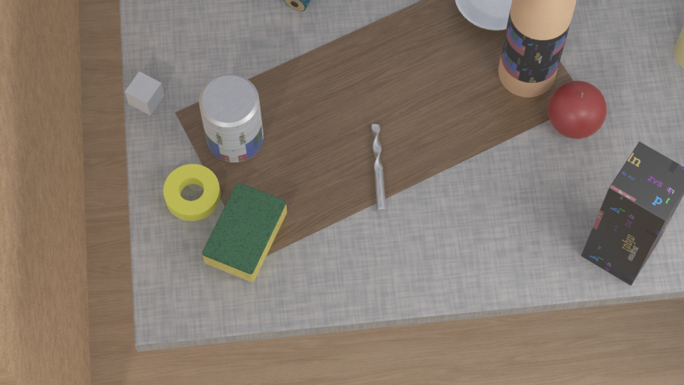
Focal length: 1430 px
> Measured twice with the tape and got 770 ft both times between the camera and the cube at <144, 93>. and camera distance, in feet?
I think there's been a mix-up: it looks like 6 ft, not 770 ft.
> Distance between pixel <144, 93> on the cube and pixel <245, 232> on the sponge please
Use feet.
approx 0.8 ft
